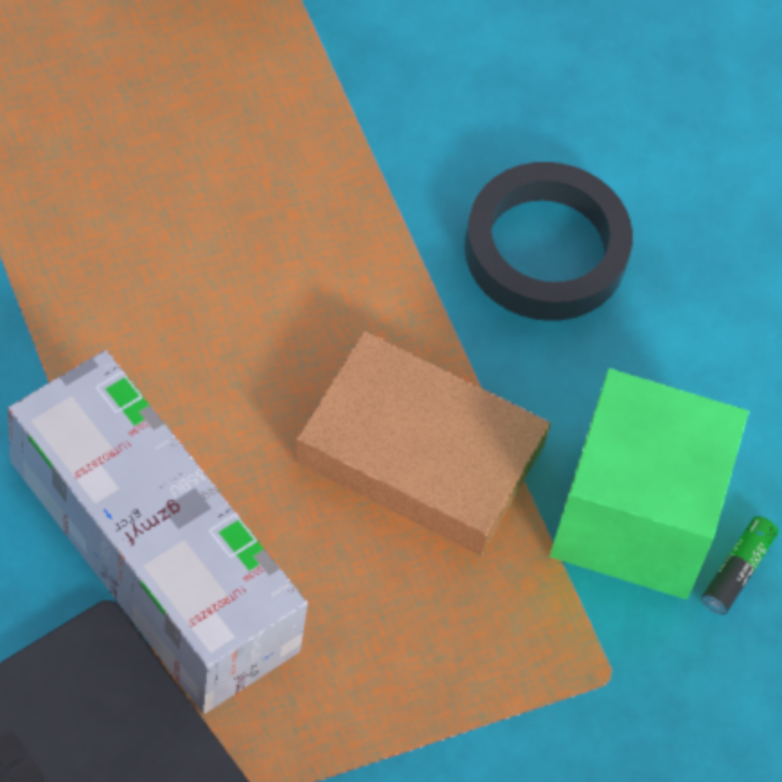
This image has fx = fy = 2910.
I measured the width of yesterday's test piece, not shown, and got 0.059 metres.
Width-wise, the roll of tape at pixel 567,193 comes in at 0.1 metres.
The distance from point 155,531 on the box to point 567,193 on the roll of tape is 0.39 metres.
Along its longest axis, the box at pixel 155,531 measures 0.22 metres.
